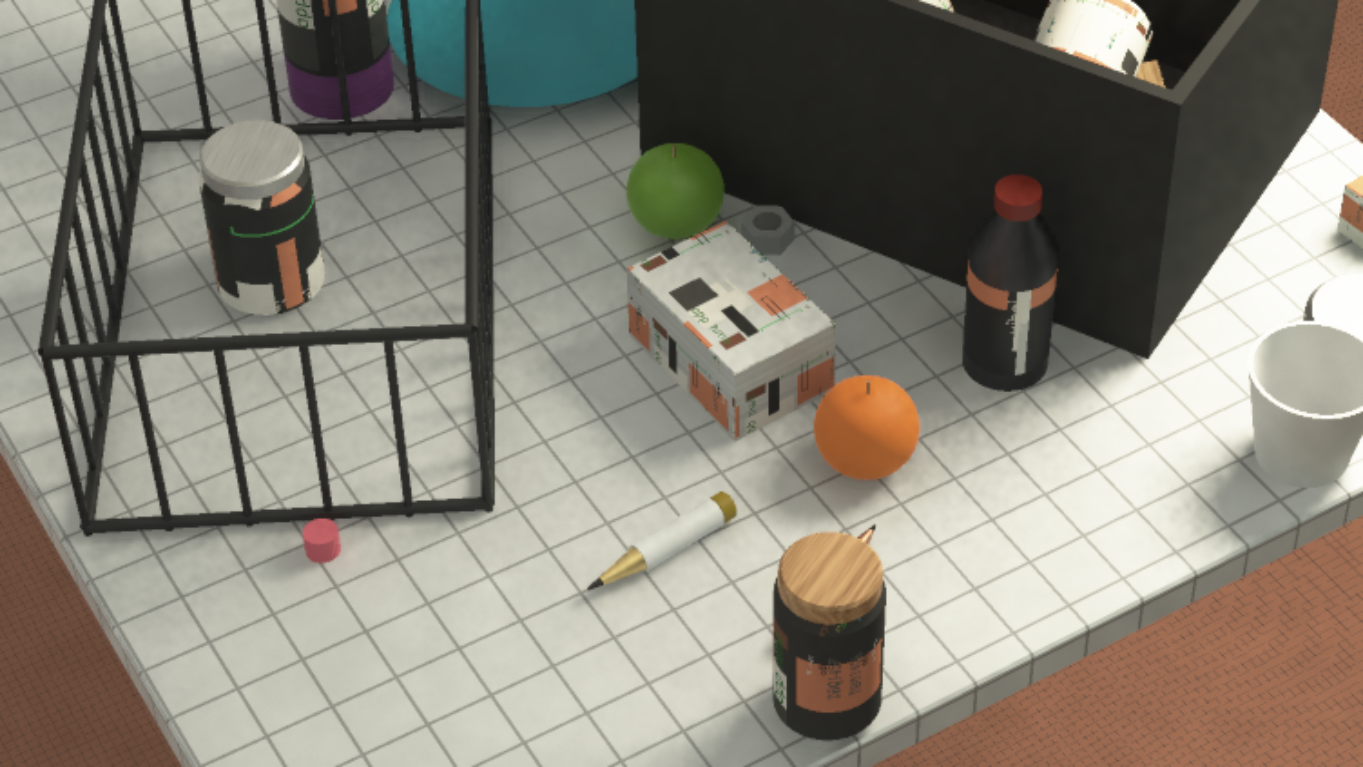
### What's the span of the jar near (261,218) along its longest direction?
0.13 meters

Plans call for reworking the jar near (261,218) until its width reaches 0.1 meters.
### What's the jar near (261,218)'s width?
0.07 meters

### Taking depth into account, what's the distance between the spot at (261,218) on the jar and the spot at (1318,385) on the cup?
0.69 meters

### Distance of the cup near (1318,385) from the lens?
1.84 meters

